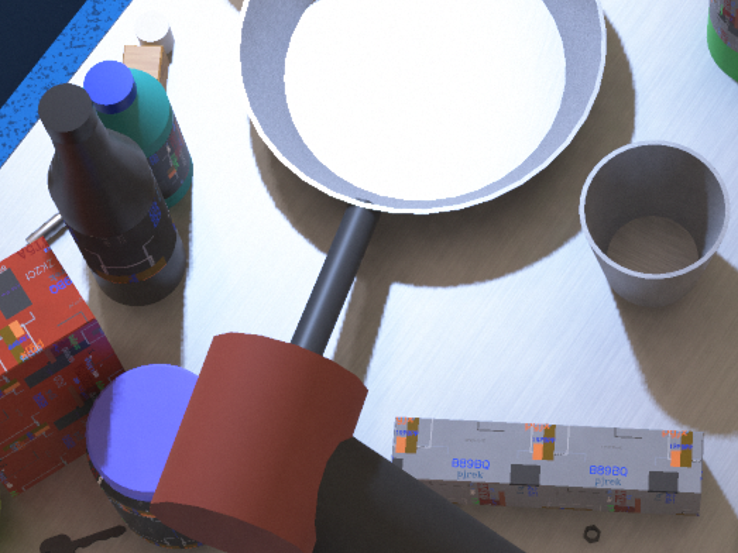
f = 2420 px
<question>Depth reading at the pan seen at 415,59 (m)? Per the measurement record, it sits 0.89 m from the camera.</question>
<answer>0.89 m</answer>
